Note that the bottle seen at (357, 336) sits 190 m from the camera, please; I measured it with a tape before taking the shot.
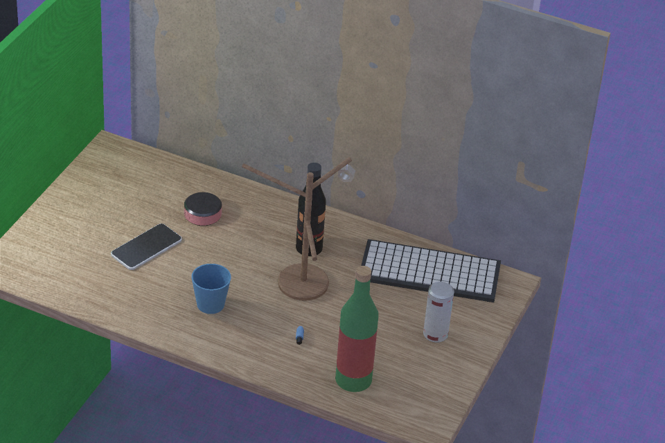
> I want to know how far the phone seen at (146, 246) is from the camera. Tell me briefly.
Somewhere near 4.07 m.
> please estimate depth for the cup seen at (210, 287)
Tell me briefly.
3.96 m from the camera.
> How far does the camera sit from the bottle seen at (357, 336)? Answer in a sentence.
It looks closer to 3.68 m, so I'd double-check that 190 m.
